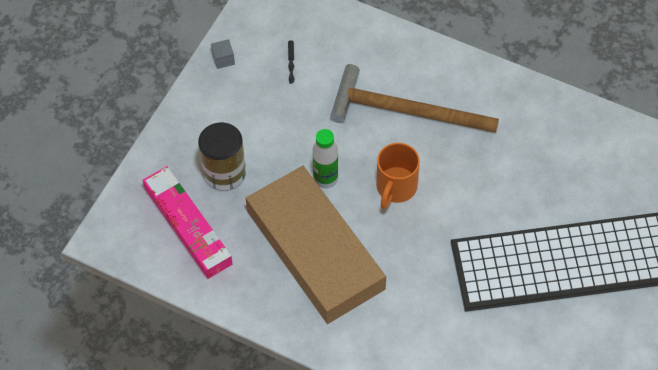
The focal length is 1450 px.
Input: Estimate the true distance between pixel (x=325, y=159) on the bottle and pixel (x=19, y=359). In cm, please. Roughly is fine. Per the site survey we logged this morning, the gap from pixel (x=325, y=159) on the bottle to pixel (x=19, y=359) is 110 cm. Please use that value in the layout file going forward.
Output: 110 cm
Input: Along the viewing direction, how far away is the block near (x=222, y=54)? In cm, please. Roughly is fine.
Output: 284 cm
